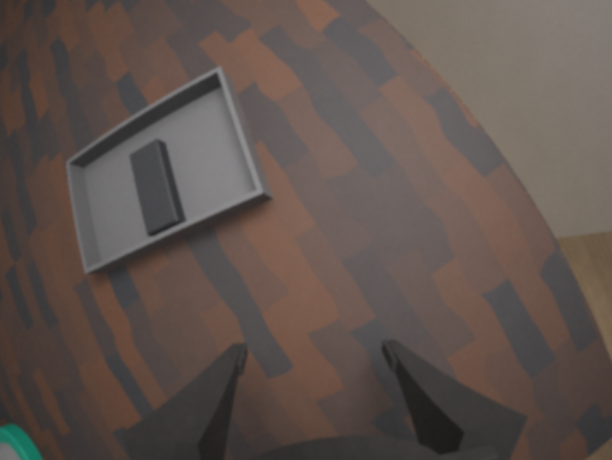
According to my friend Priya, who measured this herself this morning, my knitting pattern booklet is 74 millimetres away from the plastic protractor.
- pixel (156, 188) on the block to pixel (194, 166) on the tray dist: 30 millimetres.
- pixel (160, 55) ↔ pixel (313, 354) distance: 250 millimetres.
